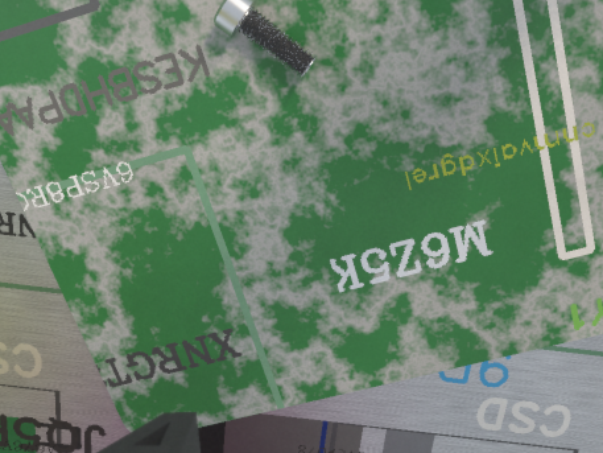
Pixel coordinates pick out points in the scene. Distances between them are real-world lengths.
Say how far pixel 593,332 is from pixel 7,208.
approximately 28.6 cm

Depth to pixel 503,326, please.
approximately 29.3 cm

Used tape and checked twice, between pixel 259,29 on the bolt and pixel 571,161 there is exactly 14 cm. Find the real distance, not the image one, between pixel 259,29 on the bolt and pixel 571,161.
14 cm

